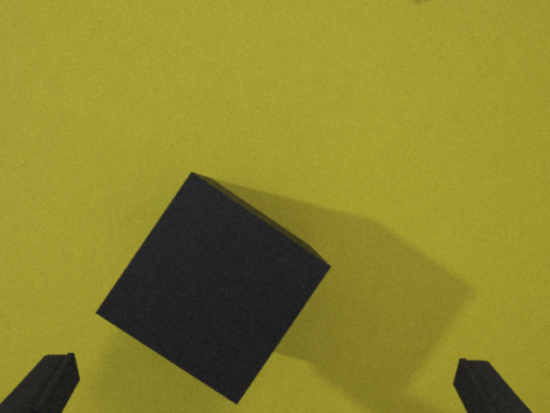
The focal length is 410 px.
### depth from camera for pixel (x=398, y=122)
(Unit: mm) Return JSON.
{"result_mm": 159}

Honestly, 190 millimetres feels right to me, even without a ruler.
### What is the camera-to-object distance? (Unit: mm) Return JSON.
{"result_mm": 159}

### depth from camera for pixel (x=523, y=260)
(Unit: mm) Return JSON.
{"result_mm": 163}

